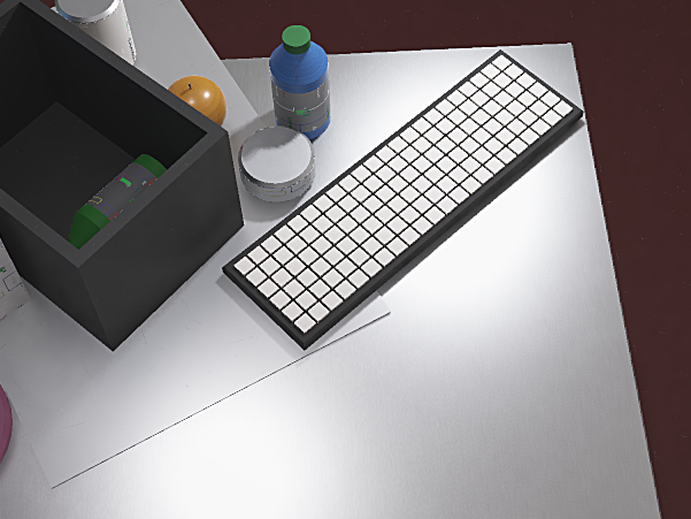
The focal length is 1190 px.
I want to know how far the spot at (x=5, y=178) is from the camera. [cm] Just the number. 134
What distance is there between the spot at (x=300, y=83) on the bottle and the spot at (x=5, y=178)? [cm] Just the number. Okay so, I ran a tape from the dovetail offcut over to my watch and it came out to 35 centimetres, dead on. 35
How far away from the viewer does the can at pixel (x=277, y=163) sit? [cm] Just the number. 131
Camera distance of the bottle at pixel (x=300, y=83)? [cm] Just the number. 128
